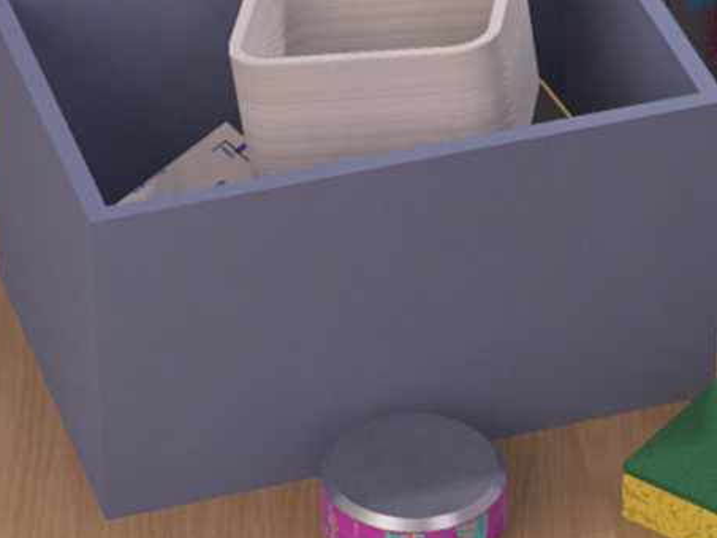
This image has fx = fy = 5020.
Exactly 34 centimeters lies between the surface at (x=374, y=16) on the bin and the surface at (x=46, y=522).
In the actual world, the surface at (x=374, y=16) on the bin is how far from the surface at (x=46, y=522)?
34 centimeters
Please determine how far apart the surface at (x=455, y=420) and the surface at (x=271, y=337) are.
approx. 11 centimeters
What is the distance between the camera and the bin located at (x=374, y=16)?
approx. 278 centimeters
